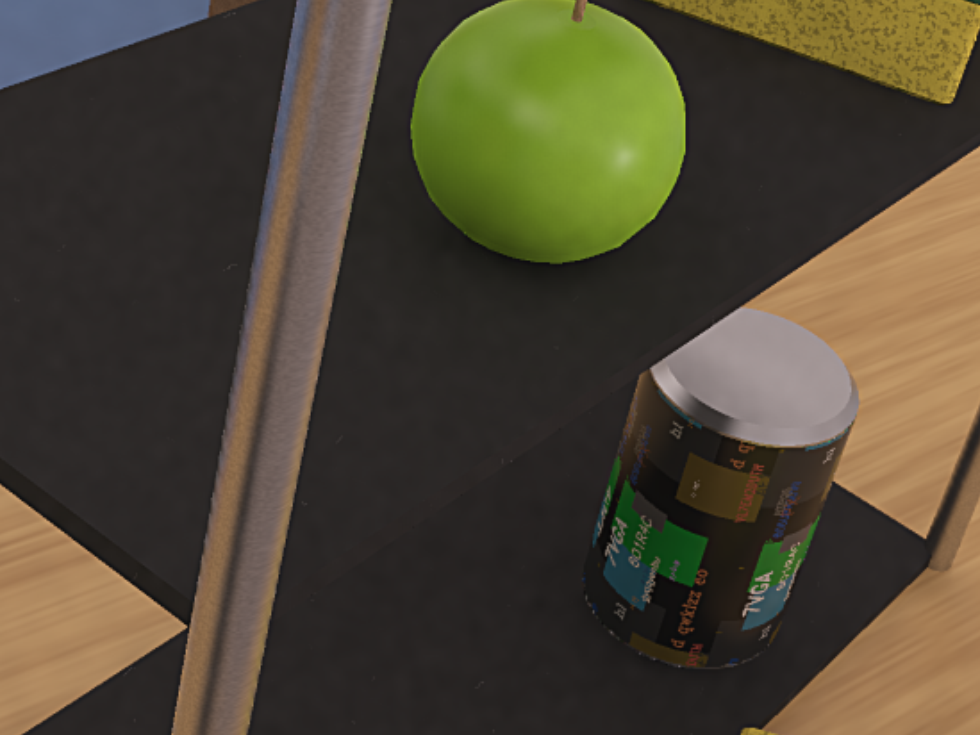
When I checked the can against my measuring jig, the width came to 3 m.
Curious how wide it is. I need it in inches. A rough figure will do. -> 3 m can't be right. It looks like about 3 inches.
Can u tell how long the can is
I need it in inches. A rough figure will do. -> My estimate is 5 inches.
